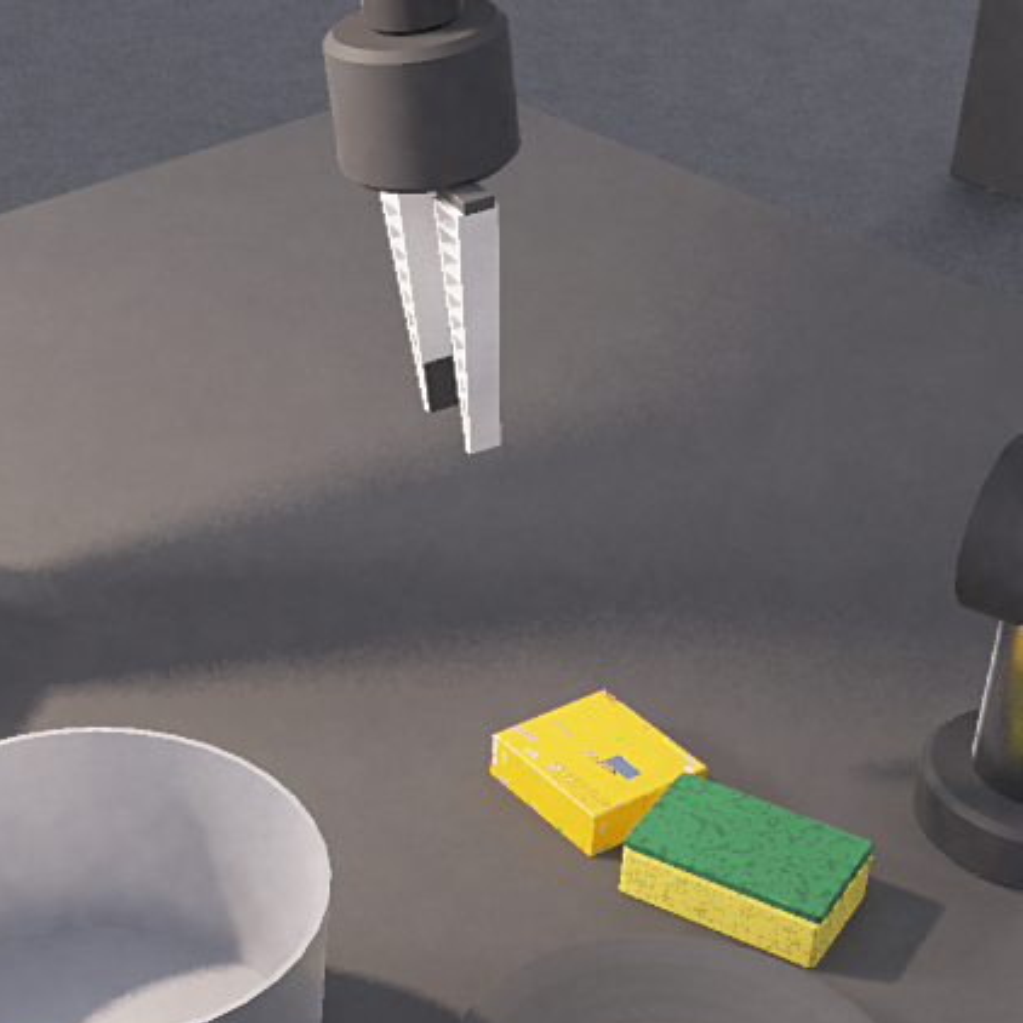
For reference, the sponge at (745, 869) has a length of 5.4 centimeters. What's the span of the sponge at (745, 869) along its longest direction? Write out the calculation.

Real span = 5.4 cm (given)
There's nothing to calculate: the length is 5.4 cm.
